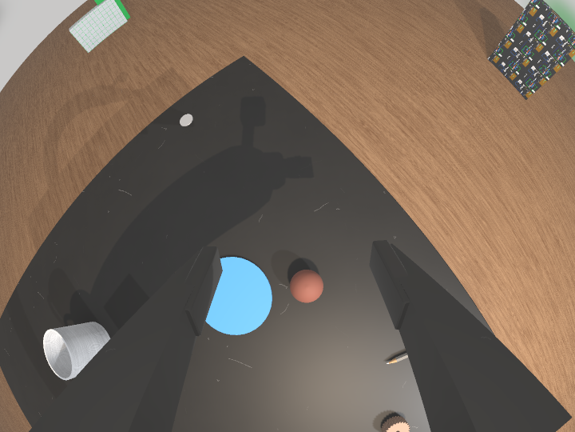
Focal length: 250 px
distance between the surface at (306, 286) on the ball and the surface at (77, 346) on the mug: 12.9 inches
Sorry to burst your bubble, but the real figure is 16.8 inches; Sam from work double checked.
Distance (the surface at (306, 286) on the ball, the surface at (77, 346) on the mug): 16.8 inches
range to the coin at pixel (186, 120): 18.8 inches
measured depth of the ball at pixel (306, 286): 14 inches
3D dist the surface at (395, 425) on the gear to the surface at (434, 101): 77.3 inches
